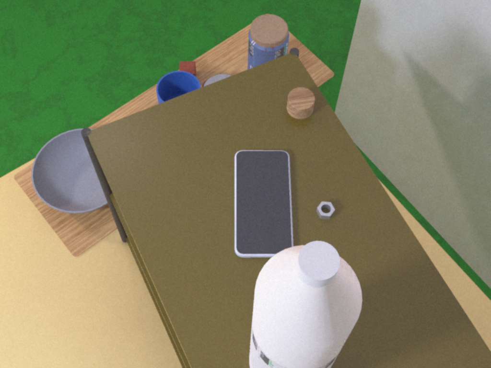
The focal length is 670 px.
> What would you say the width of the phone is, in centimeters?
7
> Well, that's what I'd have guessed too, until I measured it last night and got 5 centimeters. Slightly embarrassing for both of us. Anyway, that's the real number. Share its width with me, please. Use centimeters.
5
